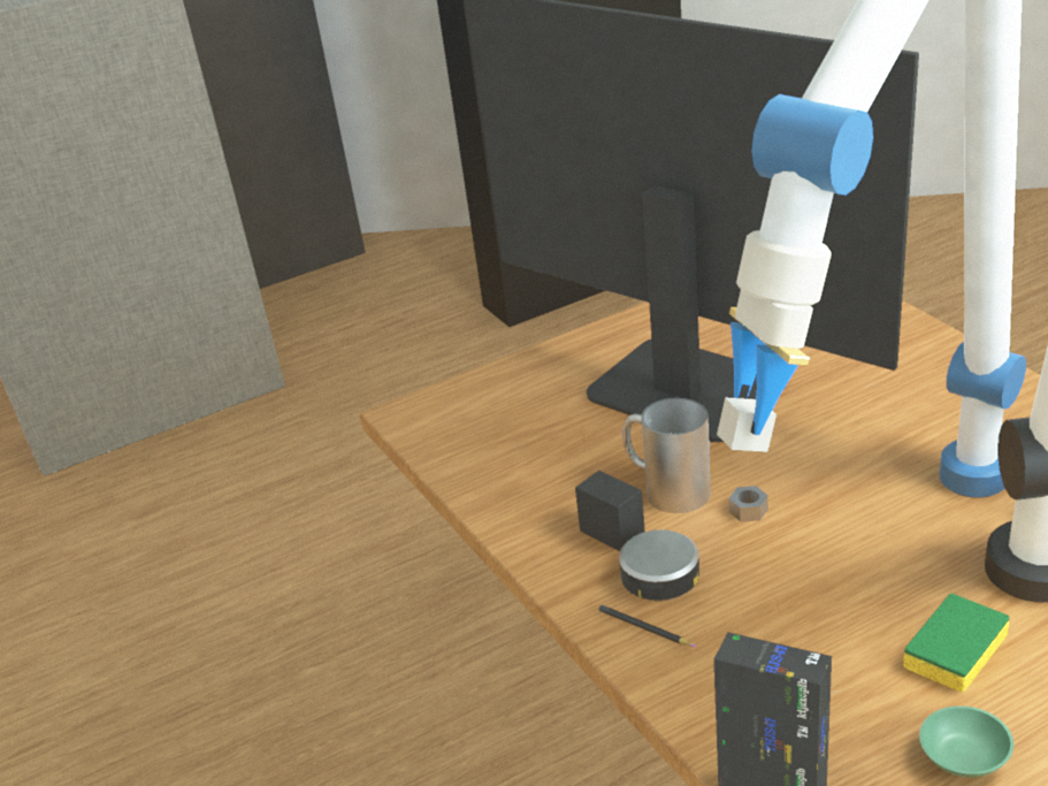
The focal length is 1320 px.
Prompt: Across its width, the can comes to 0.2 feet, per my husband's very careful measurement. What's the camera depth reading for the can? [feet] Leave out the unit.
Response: 3.4

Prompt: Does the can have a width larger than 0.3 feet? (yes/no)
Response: no

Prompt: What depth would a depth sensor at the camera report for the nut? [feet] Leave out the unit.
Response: 3.6

